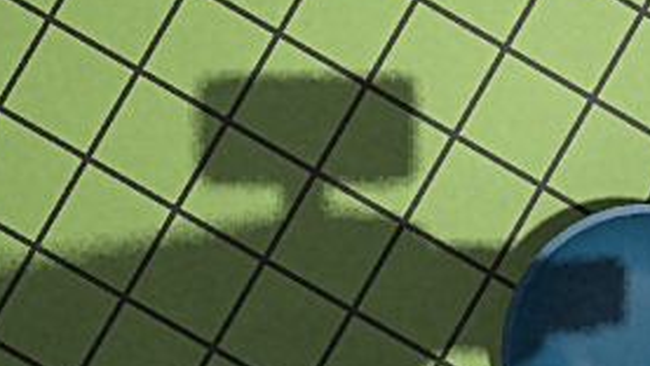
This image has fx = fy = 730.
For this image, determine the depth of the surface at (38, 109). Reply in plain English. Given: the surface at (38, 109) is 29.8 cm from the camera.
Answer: That's 29.8 cm.
